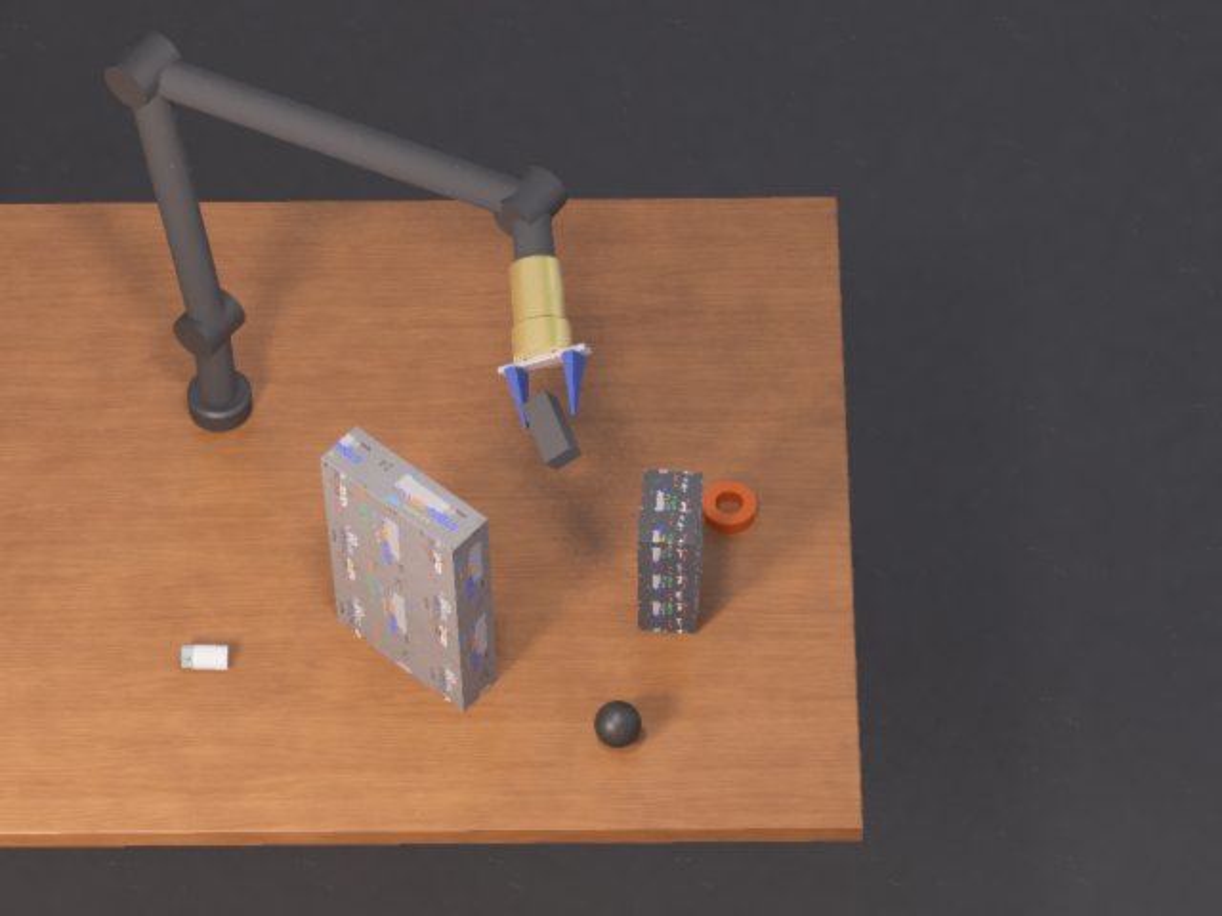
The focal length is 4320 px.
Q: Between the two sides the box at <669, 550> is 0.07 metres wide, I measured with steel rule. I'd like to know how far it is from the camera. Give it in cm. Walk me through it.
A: Actual size = 7.0 cm, as given
Edges: (638, 551), (701, 551)
Size in the image = 701 − 638 = 63 px
Distance = focal length × actual size / size in the image = 4320 × 7.0 / 63 = 480.0 cm
